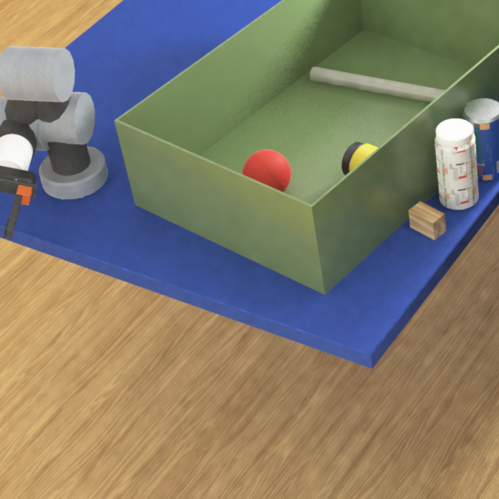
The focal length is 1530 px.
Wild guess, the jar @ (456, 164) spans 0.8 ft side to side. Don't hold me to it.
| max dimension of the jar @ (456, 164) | 0.5 ft |
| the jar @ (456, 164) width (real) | 0.2 ft |
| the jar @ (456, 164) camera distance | 7.7 ft |
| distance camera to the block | 7.7 ft |
